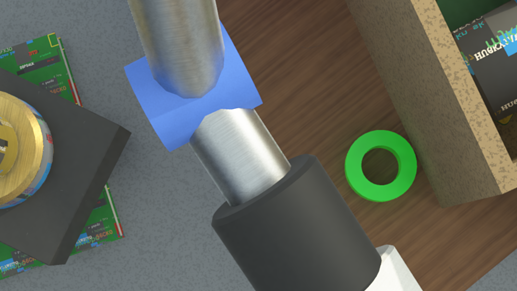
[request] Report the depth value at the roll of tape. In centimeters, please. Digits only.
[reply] 71.3
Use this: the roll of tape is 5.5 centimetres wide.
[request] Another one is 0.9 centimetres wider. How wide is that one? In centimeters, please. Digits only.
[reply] 6.4
